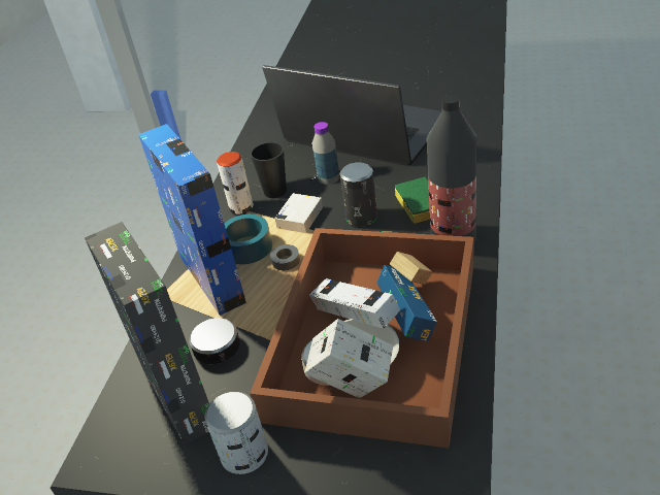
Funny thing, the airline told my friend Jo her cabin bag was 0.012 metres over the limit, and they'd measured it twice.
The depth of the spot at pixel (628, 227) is 2.764 metres.
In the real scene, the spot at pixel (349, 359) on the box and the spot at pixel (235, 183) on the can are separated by 0.622 metres, point to point.
